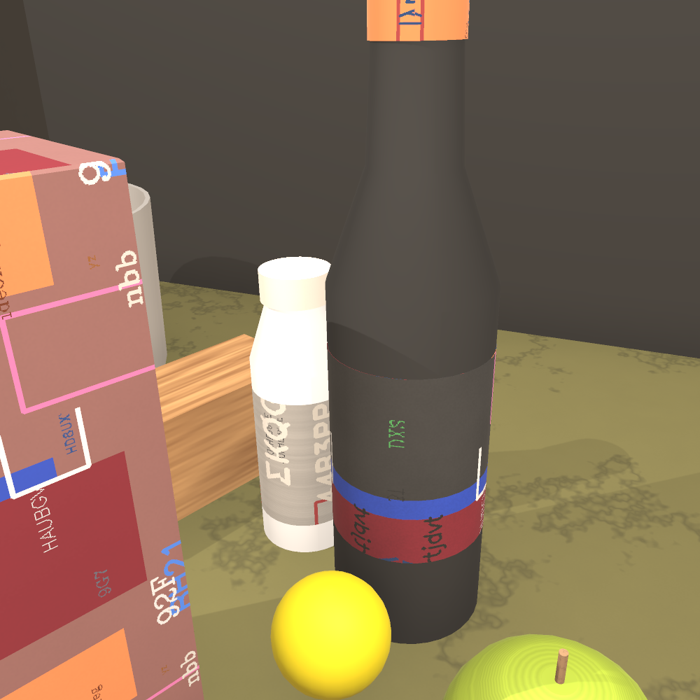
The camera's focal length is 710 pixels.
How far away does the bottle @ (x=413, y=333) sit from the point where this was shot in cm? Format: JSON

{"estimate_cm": 22.1}

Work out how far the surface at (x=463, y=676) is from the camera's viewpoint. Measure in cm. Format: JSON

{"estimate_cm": 20.4}

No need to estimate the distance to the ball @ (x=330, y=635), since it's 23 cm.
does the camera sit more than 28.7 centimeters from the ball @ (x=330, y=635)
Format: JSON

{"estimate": false}

